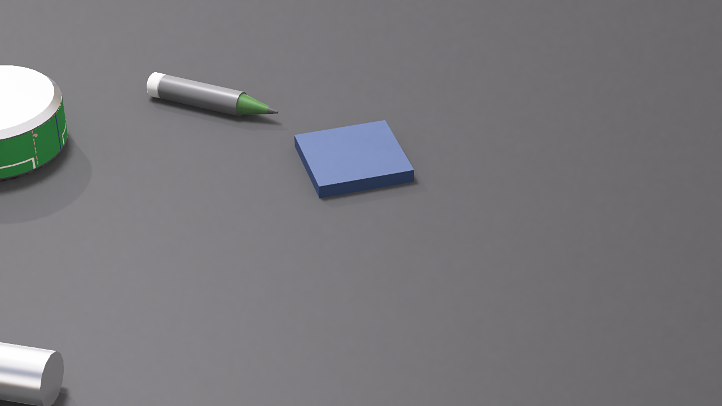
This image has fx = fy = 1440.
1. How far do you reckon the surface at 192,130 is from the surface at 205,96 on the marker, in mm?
Approximately 25 millimetres.
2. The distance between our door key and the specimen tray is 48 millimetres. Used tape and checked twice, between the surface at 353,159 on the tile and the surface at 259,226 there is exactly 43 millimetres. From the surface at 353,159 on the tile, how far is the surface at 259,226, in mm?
According to the information above, 43 millimetres.
